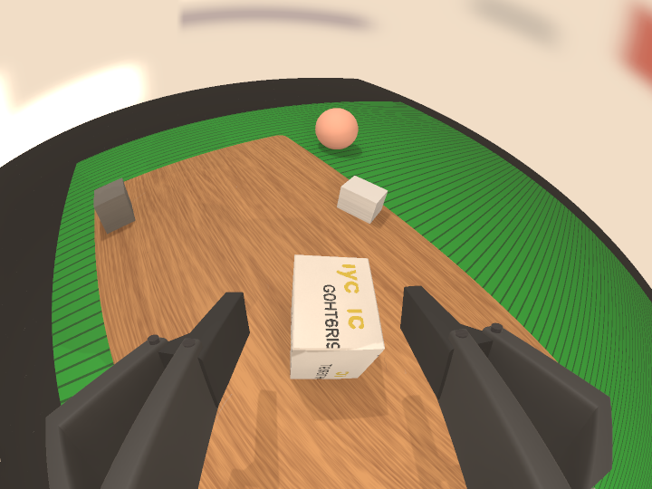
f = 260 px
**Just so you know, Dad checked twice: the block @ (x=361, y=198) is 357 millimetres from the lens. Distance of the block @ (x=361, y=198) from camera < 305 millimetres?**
Nope

